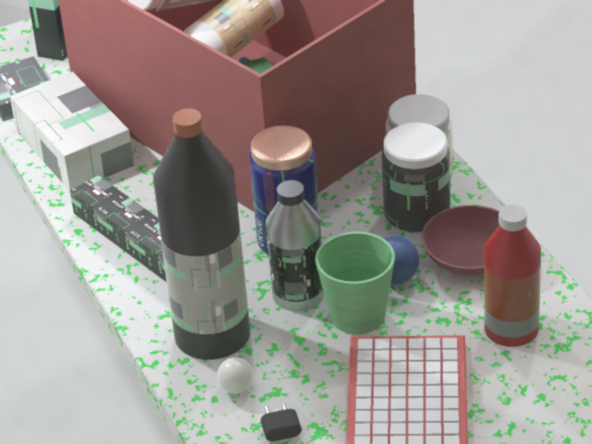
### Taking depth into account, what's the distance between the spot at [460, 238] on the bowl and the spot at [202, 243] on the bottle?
1.3 ft.

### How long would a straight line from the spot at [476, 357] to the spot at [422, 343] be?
0.2 ft.

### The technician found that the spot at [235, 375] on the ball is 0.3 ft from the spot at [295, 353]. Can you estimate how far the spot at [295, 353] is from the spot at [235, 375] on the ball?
0.3 ft.

